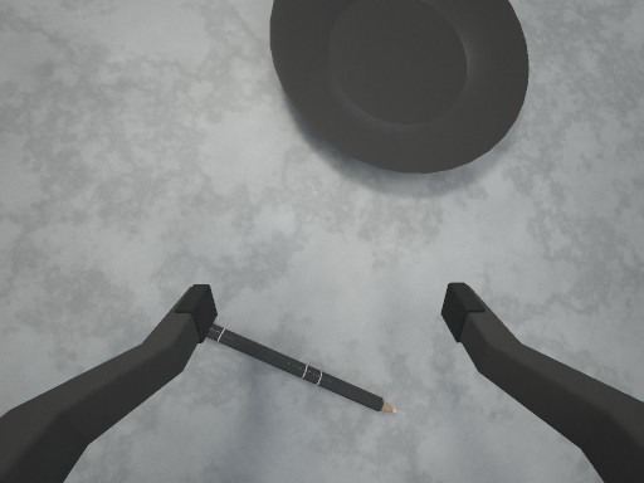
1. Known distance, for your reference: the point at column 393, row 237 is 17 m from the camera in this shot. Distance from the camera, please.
That 17 m doesn't fit this picture. I'd estimate 17.1 centimetres.
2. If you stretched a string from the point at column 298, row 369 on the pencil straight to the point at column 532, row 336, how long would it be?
About 15.5 centimetres.
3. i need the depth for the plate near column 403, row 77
Looks like 18.2 centimetres.
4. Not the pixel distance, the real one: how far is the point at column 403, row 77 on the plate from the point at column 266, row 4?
It's about 10.7 centimetres.
